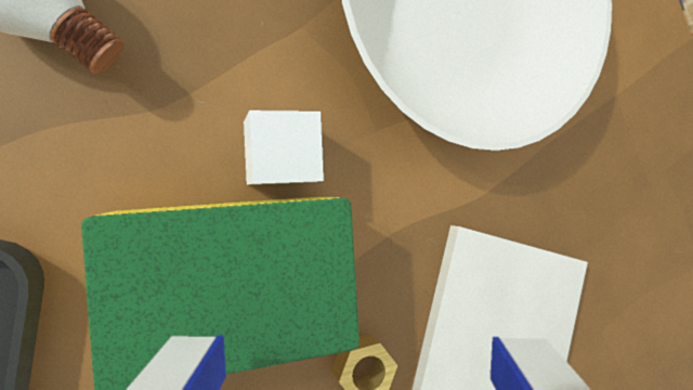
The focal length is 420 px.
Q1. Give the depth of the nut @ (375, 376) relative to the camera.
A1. The nut @ (375, 376) sits about 8.1 in away.

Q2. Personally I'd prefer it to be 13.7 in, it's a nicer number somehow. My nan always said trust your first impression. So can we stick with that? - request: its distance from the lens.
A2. 8.1 in or so.

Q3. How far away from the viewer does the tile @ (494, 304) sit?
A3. I'd estimate 8.9 in.

